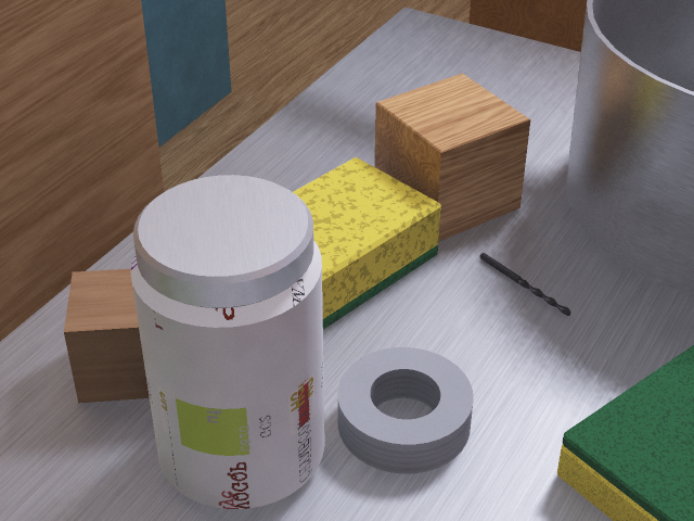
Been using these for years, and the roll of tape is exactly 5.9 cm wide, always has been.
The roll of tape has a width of 5.9 cm.
